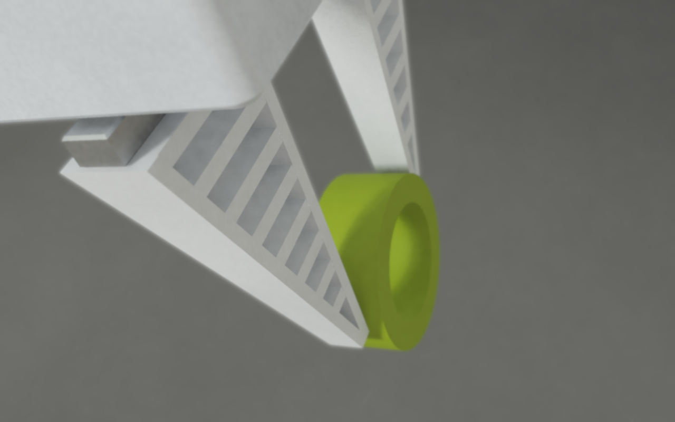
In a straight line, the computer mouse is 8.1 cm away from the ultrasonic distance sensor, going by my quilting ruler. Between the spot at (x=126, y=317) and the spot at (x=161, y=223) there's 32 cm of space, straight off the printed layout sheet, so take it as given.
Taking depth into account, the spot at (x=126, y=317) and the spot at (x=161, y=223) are 32 cm apart.
